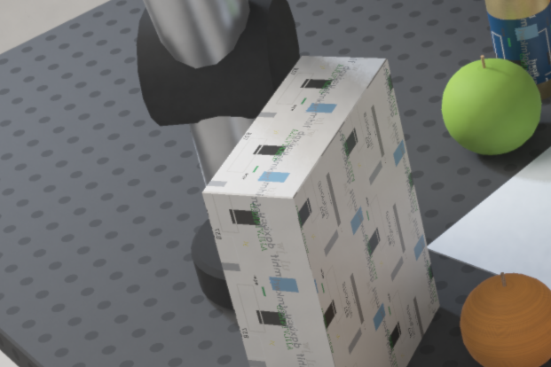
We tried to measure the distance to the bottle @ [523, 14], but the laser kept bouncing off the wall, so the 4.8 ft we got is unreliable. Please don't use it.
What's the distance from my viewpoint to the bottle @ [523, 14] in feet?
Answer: Approx. 5.4 ft.
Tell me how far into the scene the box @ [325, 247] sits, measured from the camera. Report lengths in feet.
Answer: Approx. 4.3 ft.
